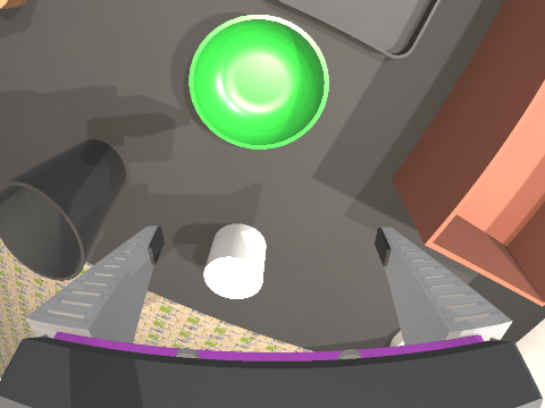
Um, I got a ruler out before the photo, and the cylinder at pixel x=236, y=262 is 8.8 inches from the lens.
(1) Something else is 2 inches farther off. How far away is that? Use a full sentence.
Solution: That would be 10.8 inches.
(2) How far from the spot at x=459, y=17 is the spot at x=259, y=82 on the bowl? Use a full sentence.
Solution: Taking depth into account, the spot at x=259, y=82 on the bowl and the spot at x=459, y=17 are 5.4 inches apart.
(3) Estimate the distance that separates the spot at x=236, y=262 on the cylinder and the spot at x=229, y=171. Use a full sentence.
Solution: The segment joining the spot at x=236, y=262 on the cylinder and the spot at x=229, y=171 has a length of 2.5 inches.
